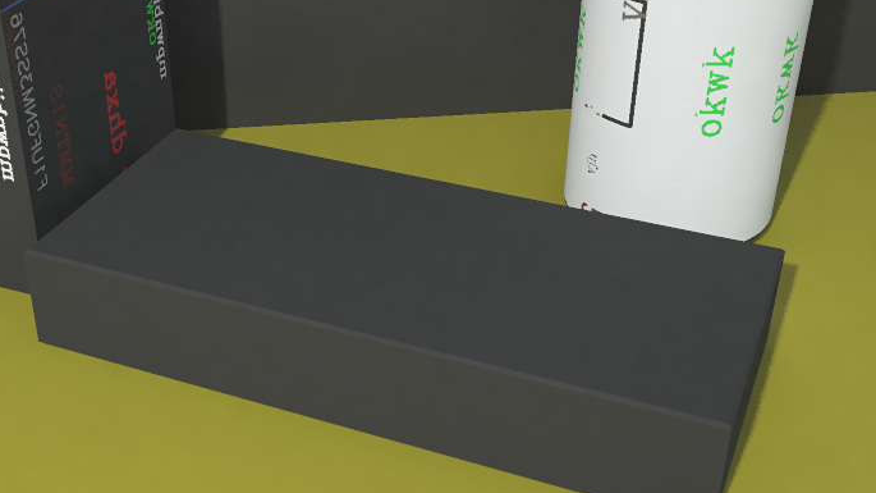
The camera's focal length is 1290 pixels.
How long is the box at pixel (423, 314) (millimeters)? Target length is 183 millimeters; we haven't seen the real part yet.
Approximately 152 millimeters.
